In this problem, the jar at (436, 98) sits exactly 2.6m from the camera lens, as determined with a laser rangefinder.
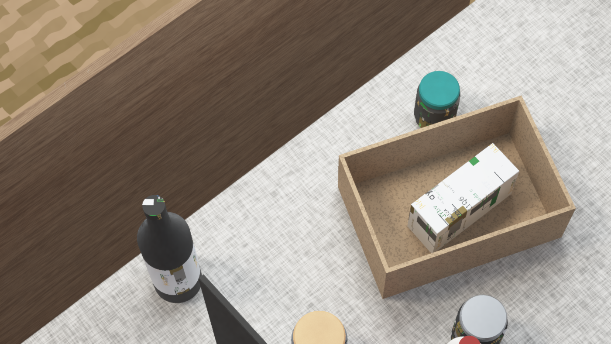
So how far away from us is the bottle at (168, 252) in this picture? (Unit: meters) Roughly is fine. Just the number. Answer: 2.3
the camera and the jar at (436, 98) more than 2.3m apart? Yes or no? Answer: yes
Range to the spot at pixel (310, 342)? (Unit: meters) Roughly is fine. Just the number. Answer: 2.4
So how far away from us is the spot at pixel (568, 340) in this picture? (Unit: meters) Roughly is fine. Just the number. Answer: 2.5
